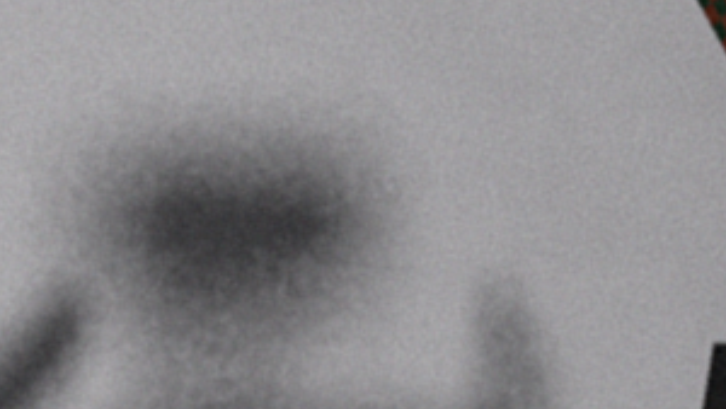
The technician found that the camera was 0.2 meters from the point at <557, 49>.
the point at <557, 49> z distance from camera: 0.2 meters
